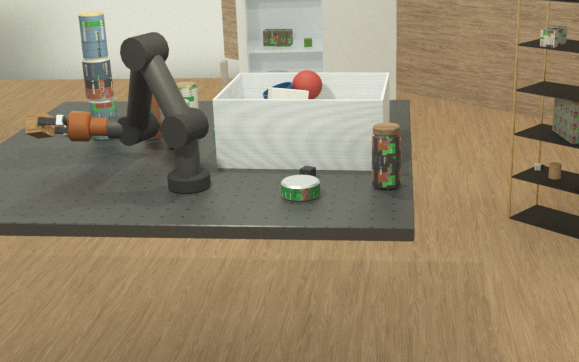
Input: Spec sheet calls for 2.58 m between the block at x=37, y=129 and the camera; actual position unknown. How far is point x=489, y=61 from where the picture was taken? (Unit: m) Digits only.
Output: 5.58
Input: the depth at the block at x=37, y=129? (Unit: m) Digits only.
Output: 2.1
